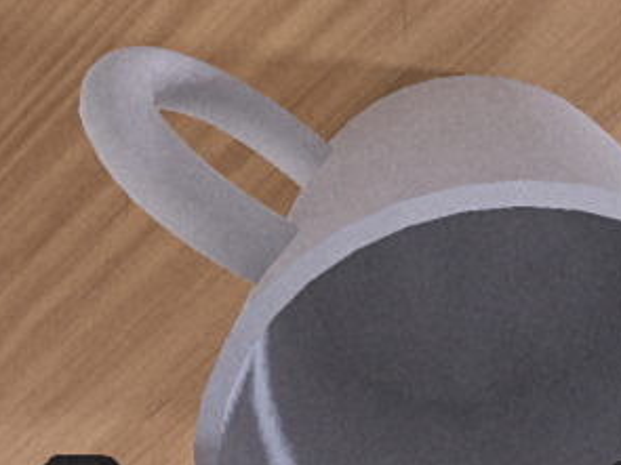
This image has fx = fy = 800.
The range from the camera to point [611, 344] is 17.6 centimeters.
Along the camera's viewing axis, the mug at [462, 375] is 18.9 centimeters out.
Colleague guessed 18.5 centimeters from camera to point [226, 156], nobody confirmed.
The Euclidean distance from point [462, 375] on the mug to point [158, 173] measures 10.9 centimeters.
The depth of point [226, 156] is 18.3 centimeters.
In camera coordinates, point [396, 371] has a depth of 19.1 centimeters.
